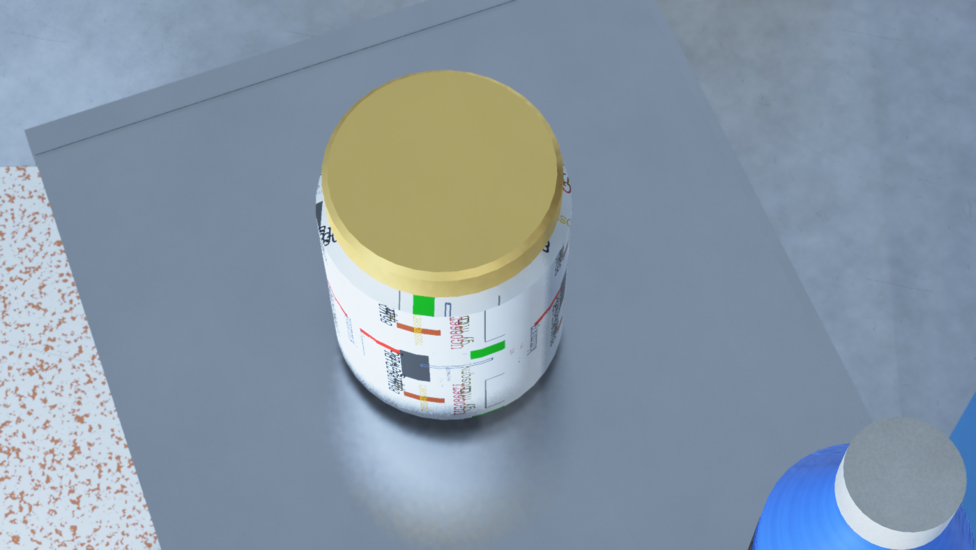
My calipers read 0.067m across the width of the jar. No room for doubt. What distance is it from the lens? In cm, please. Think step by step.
True span = 6.7 cm, as given
Edges: (325, 266), (570, 223)
Span in the image = √((570 - 325)² + (266 - 223)²) = 249 px
Focal length ≈ 1900 px
Distance = focal length × true span / span in the image = 1900 × 6.7 / 249 = 51.1 cm
